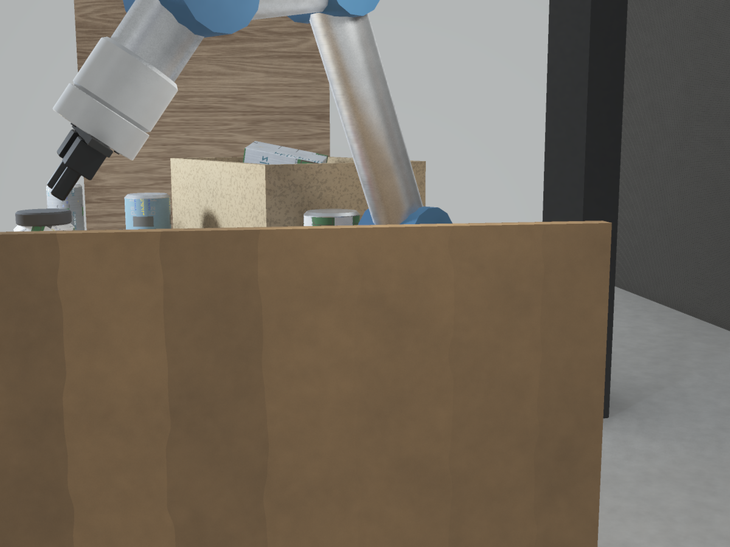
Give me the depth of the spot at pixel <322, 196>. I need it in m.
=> about 1.187 meters
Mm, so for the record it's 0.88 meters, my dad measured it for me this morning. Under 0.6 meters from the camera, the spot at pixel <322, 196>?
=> no
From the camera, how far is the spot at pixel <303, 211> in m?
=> about 0.871 meters
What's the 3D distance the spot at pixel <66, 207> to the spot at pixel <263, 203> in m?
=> about 0.273 meters
